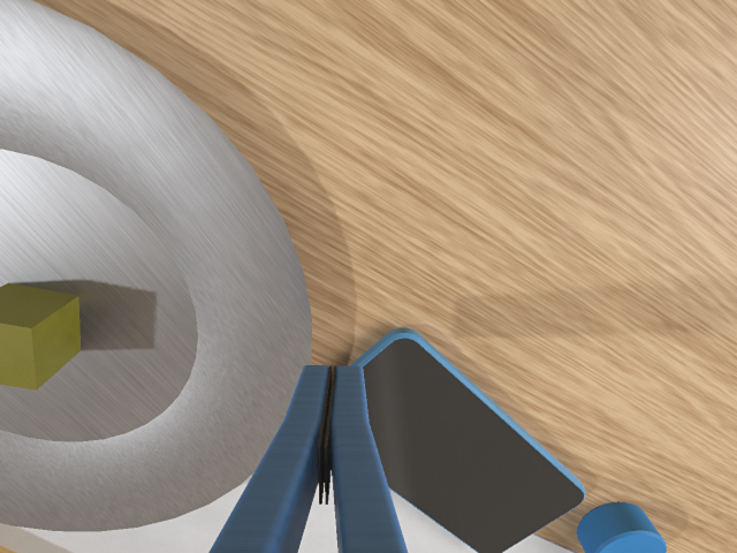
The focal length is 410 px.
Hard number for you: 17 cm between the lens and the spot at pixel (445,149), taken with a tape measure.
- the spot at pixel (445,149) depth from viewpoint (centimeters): 17
